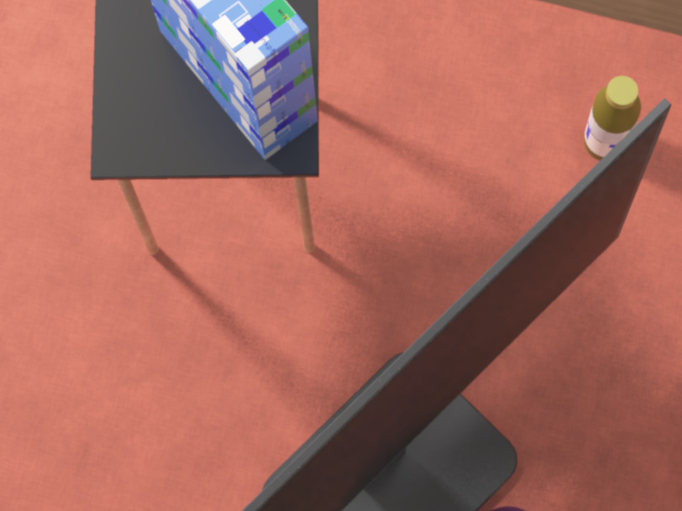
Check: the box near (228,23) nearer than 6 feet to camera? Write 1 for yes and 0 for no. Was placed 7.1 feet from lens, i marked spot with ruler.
0

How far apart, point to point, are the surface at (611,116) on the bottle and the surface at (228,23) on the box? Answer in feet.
2.5

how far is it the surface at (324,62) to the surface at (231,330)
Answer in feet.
1.4

